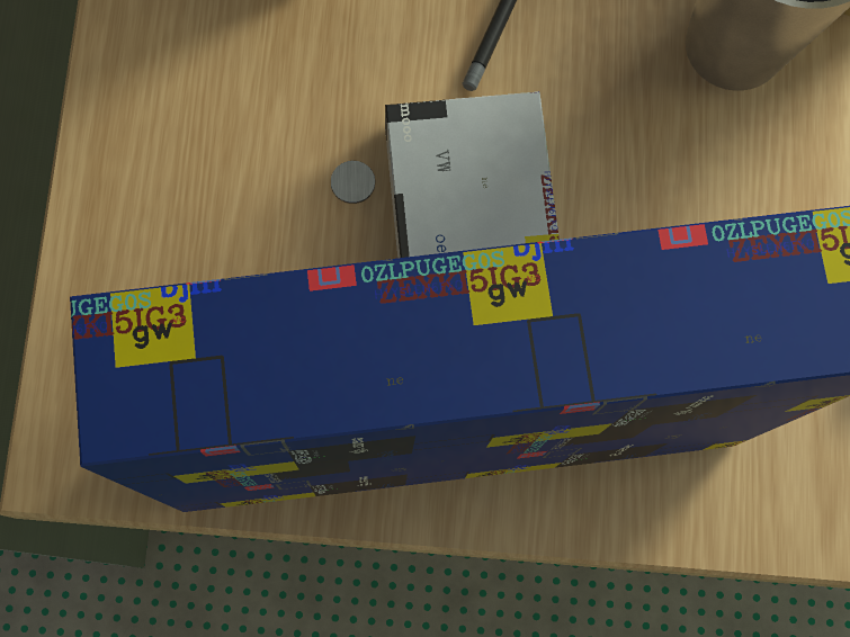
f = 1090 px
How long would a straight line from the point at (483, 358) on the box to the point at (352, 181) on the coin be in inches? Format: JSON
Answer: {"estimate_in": 8.9}
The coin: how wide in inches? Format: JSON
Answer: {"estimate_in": 0.8}
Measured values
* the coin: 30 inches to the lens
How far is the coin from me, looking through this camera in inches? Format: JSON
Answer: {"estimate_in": 30}
